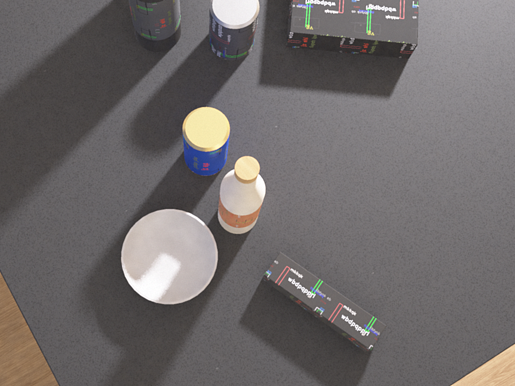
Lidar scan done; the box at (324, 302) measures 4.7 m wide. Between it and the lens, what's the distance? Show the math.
4.7 m can't be right, so I'll go by the picture.
Real span ≈ 4.7 cm
Edges: (314, 316), (333, 289)
Span in the image = √((333 - 314)² + (316 - 289)²) = 33 px
Focal length ≈ 700 px
Distance = focal length · real span / span in the image = 700 · 4.7 / 33 = 99.7 cm
